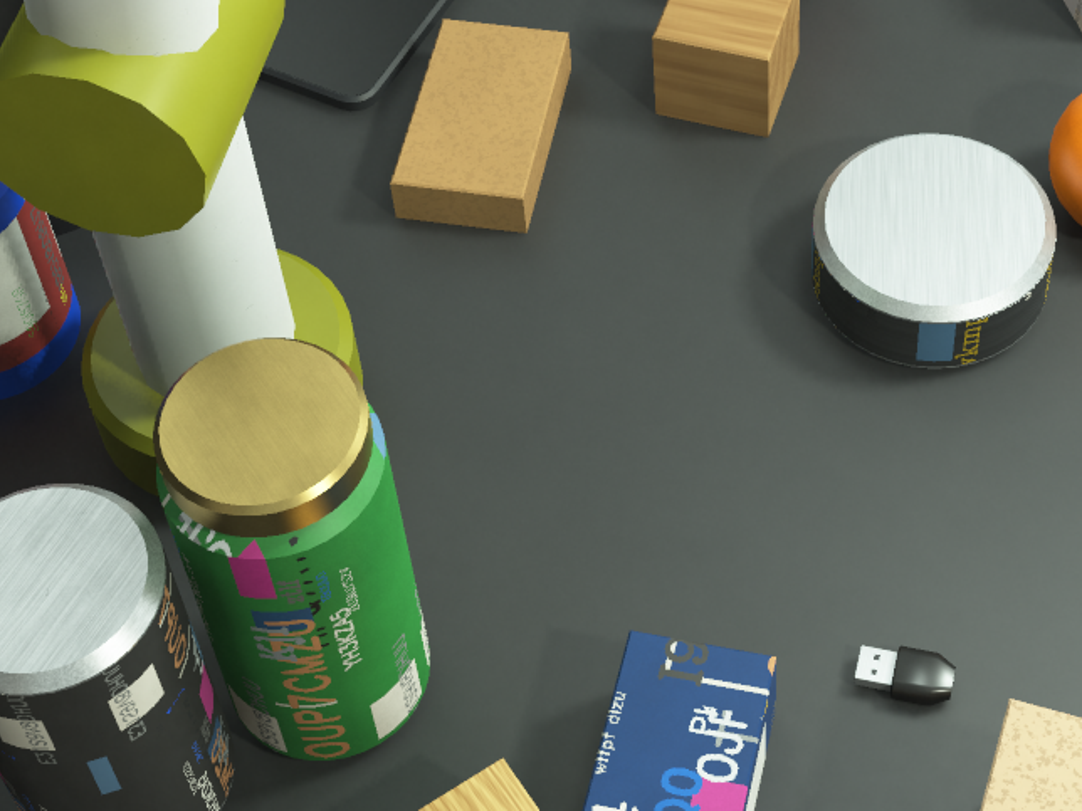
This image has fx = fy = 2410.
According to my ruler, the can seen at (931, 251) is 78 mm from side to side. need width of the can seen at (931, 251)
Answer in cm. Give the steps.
True span = 7.8 cm (from the question)
No estimate is needed, so the answer is 7.8 cm.
